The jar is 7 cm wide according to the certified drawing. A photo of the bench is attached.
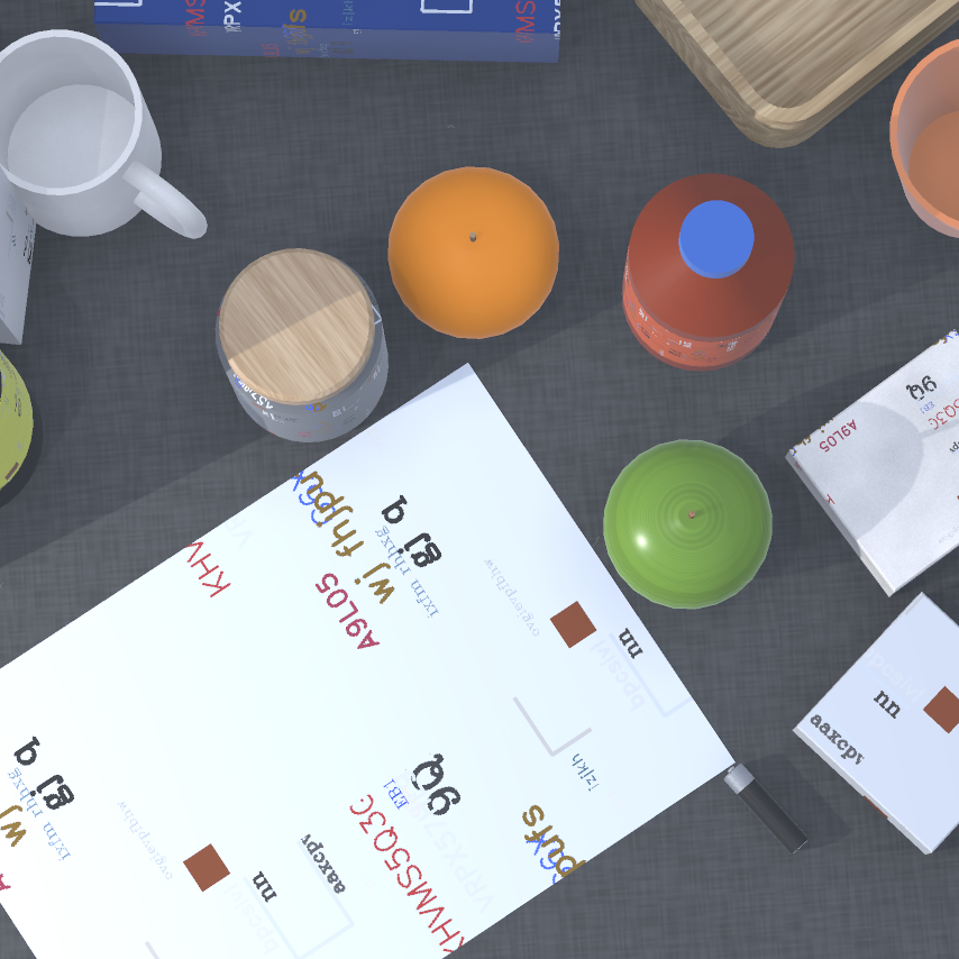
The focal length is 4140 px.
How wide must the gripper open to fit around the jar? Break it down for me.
Actual size ≈ 7.0 cm (as stated)
So the width is 7.0 cm.
